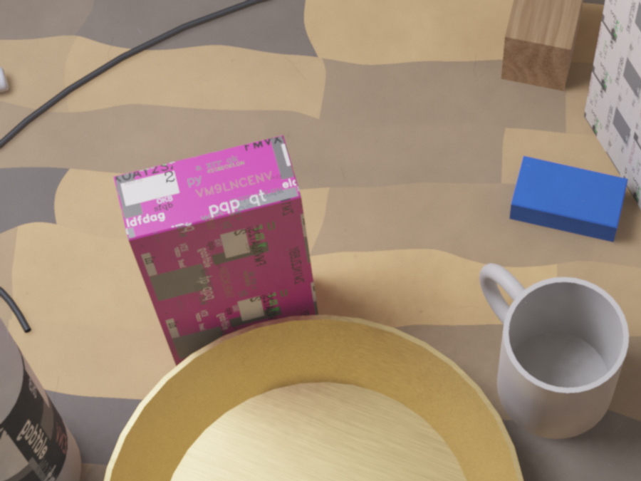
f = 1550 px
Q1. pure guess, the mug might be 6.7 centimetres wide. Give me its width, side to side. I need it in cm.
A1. Approximately 7.4 centimeters

